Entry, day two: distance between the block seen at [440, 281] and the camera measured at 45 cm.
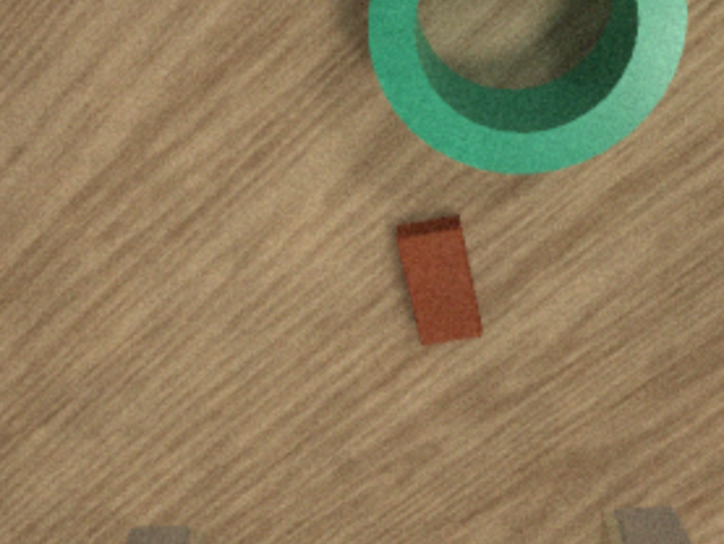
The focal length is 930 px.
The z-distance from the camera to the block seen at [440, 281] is 45 cm.
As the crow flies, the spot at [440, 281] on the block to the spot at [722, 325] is 14.6 cm.
